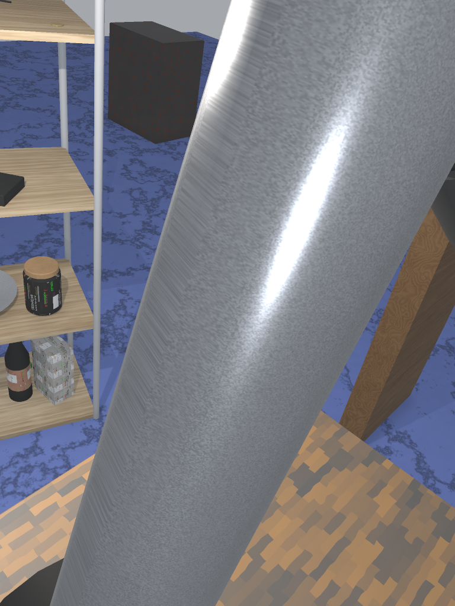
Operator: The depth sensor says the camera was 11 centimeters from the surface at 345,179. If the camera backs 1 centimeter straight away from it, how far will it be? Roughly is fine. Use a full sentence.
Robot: It works out to 12 centimeters.
